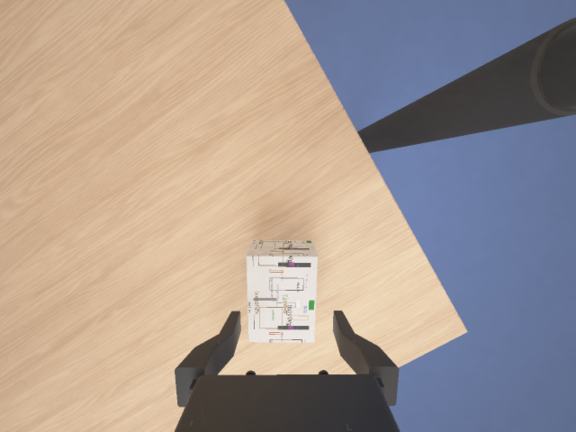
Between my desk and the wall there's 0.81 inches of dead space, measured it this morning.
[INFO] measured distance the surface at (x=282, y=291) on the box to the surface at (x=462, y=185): 52.1 inches
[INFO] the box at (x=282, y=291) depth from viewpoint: 9.5 inches
